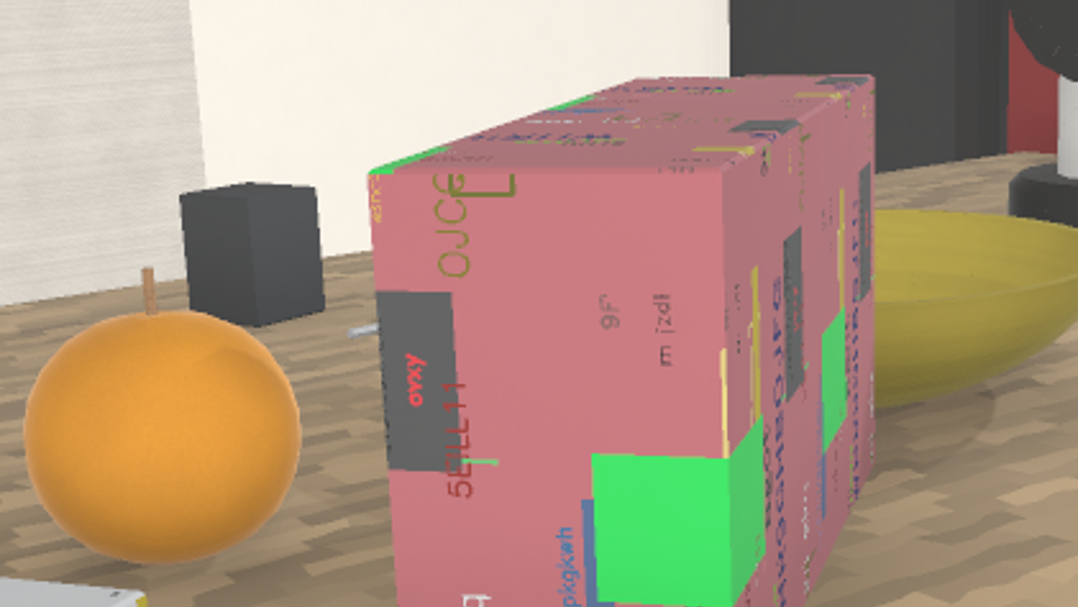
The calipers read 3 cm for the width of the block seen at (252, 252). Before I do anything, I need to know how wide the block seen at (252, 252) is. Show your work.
Actual size ≈ 3.0 cm (given)
Answer: 3.0 cm
